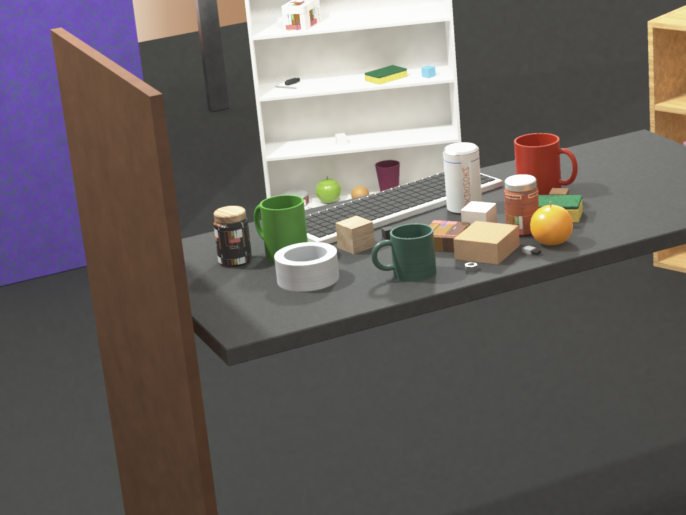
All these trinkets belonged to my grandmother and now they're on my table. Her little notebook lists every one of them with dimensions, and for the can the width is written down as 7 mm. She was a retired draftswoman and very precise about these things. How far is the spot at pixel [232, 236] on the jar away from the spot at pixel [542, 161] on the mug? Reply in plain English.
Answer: approx 61 centimetres
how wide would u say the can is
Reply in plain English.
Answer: About 7 centimetres, going by the photo. Is 7 mm a typo?
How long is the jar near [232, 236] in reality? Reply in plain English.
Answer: Roughly 11 centimetres at its longest.
